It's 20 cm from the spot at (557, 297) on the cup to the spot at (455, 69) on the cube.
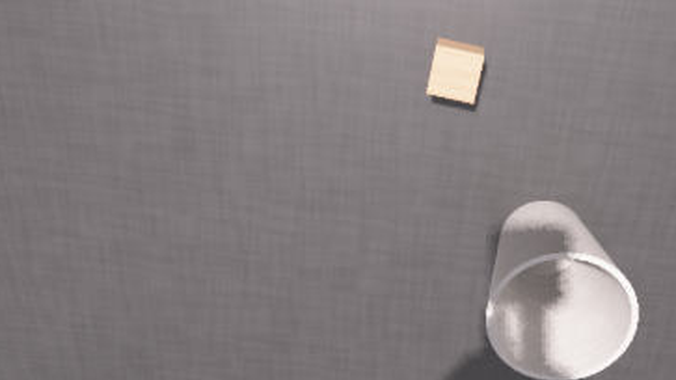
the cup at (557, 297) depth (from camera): 50.6 cm
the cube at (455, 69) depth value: 46 cm
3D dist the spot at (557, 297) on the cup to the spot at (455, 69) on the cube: 20 cm
